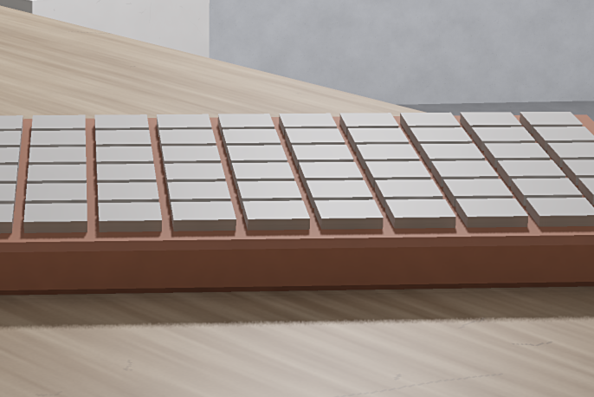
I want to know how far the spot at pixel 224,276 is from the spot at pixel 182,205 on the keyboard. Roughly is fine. 1 in
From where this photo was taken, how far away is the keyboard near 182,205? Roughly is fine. 20 in
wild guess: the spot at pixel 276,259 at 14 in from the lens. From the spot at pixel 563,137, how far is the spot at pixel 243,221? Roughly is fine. 5 in
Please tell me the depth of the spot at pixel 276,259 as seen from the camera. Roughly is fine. 20 in
